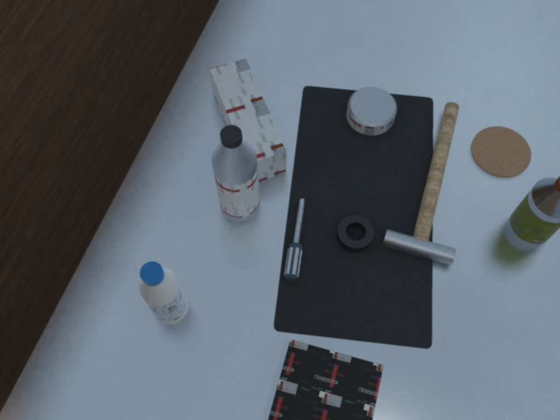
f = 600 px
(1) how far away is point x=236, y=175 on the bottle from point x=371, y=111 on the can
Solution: 12 inches
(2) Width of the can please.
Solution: 3 inches
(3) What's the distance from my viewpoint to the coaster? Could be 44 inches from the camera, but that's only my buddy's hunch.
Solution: 41 inches
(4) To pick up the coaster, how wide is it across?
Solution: 4 inches
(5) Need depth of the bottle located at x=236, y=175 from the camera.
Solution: 33 inches
